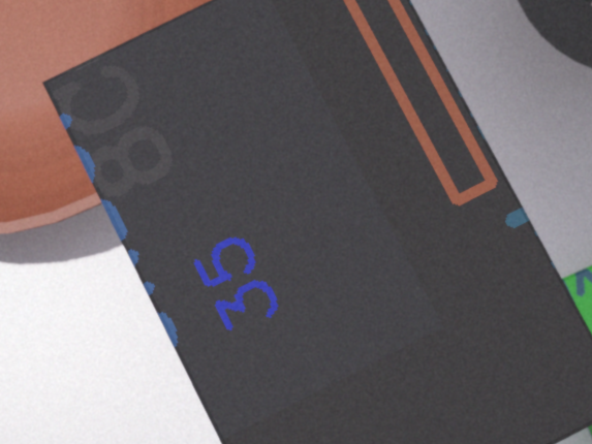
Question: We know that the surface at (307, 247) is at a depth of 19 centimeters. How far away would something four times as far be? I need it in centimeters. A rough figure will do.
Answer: 76 centimeters

